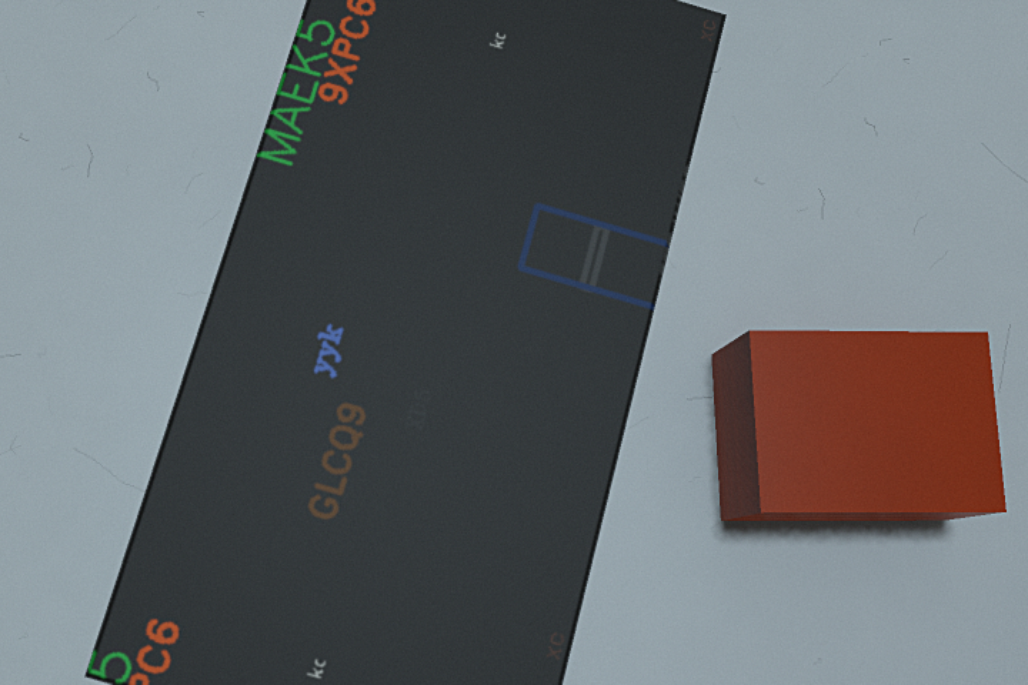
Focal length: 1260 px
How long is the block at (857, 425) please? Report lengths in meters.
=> Around 0.053 meters.
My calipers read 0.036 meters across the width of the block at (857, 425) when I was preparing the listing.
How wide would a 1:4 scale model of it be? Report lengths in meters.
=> 0.009 meters.
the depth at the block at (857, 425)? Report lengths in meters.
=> Around 0.24 meters.
